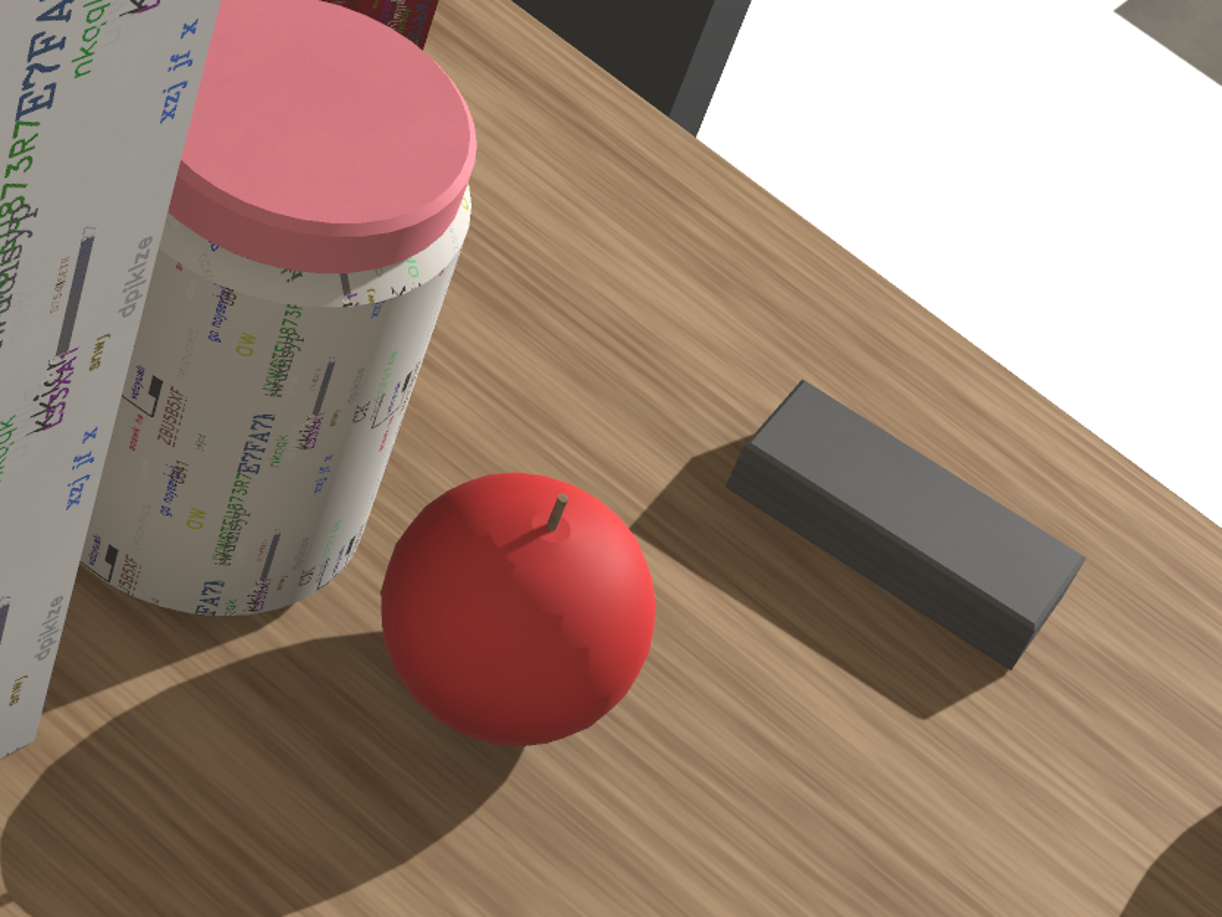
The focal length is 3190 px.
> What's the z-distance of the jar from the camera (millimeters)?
681 millimetres.
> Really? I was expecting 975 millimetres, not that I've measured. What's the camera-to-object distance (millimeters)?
681 millimetres.
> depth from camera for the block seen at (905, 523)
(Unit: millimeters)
820 millimetres.
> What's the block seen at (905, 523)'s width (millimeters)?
36 millimetres.
